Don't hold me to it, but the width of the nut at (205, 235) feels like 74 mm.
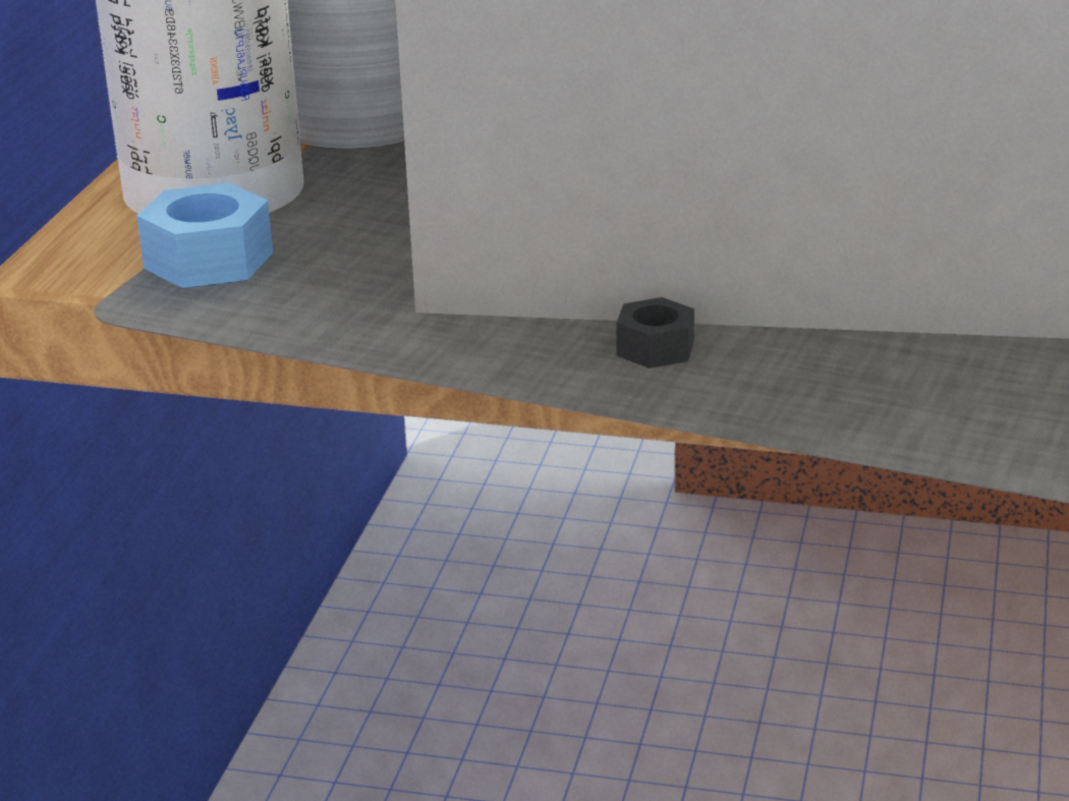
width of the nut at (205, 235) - 36 mm
